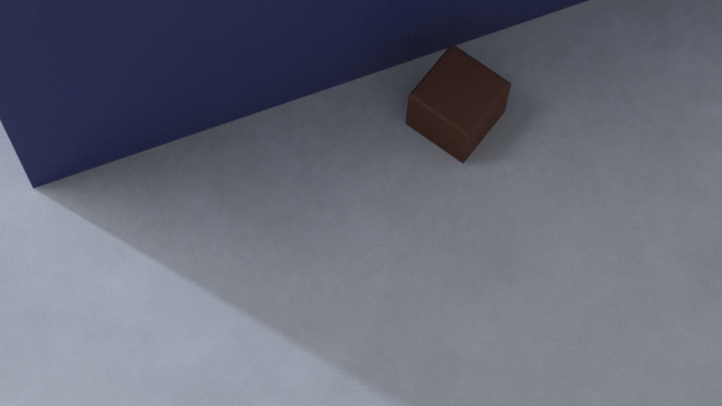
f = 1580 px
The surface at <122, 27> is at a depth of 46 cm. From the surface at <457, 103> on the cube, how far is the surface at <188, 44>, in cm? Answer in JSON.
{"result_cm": 9.5}
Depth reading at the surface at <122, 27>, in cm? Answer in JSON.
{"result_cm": 46}
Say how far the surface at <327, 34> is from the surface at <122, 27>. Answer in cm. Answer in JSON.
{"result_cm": 8}
